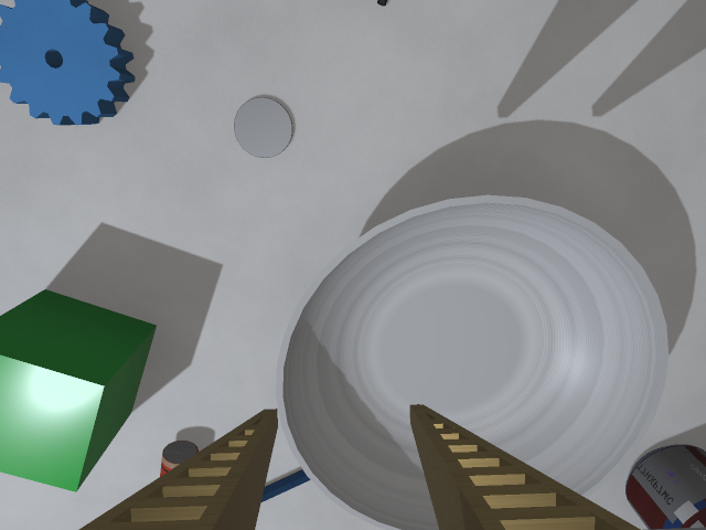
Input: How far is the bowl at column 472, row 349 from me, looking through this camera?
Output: ~240 mm
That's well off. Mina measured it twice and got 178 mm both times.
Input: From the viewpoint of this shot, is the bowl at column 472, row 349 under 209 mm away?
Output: Yes
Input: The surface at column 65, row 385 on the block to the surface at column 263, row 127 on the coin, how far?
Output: ~98 mm
